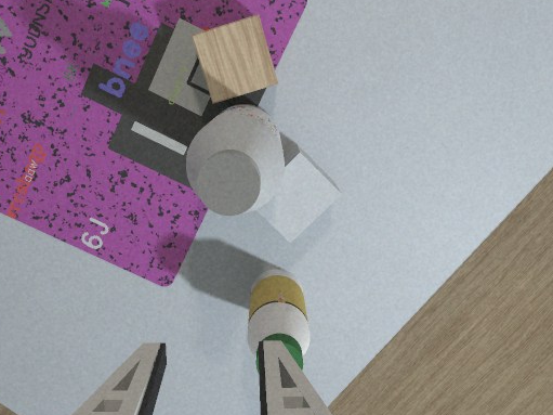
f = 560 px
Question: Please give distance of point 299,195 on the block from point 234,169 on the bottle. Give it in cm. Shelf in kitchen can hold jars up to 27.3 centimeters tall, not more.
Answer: 14.5 centimetres

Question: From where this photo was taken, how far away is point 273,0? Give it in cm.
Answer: 41.3 centimetres

